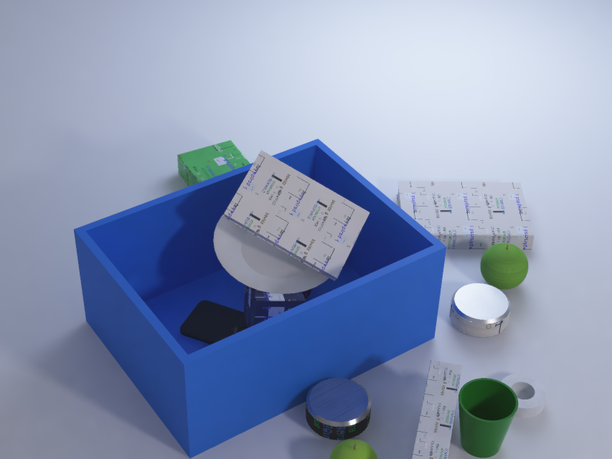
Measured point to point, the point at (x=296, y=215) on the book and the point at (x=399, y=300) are 0.18 m apart.
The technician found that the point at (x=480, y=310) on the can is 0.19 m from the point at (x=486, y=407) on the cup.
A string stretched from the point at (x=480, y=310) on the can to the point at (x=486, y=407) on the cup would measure 0.19 m.
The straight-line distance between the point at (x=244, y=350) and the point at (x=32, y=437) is 0.32 m.
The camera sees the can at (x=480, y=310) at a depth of 1.64 m.
